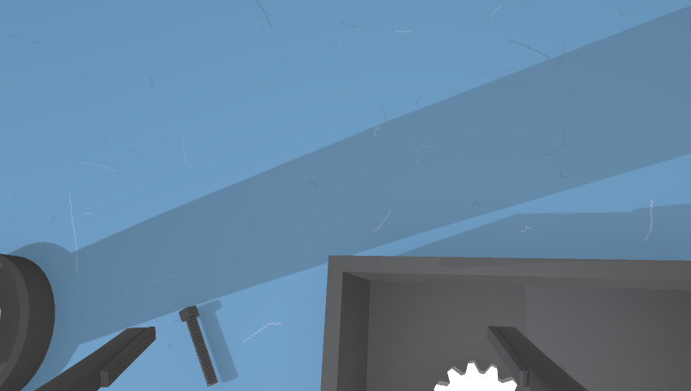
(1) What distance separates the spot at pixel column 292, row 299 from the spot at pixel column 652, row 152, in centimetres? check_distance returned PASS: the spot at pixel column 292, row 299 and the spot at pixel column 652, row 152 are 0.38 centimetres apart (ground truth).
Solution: About 18.2 centimetres, going by the photo. Is 0.38 centimetres a typo?
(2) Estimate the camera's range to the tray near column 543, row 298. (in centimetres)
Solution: 20.1 centimetres from the camera.
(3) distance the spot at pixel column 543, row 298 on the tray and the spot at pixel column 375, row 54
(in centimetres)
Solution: Around 15.3 centimetres.
